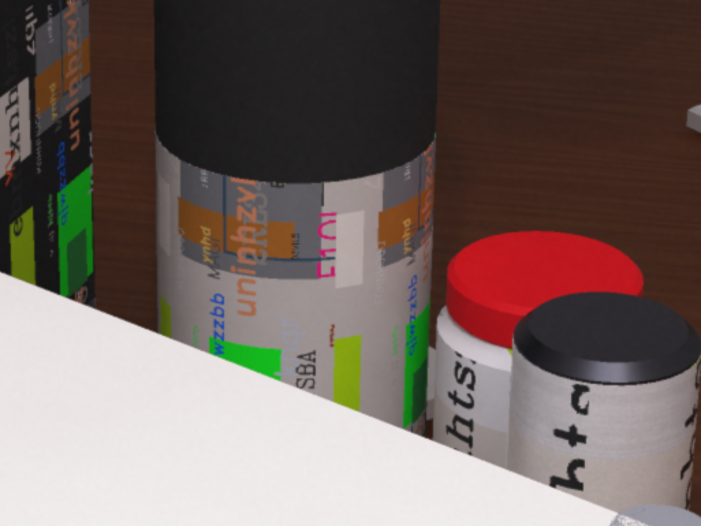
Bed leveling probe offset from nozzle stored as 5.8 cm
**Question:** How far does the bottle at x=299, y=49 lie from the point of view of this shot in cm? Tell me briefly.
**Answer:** Roughly 77.1 cm from the viewpoint.

